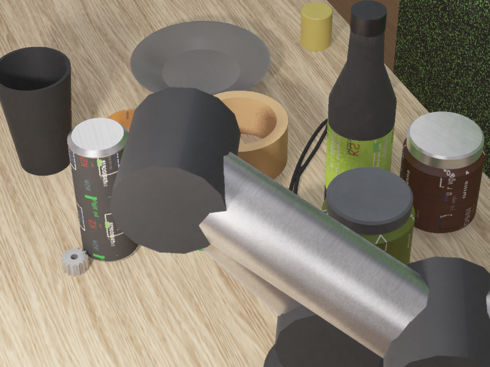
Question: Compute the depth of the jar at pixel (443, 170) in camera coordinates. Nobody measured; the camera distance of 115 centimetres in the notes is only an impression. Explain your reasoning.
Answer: Actual size ≈ 11.4 cm
Edge pixels: (434, 233), (448, 112)
Apparent size = √((448 − 434)² + (233 − 112)²) = 122 px
Focal length ≈ 1140 px
Depth = focal length × actual size ÷ apparent size = 1140 × 11.4 ÷ 122 = 106.5 cm
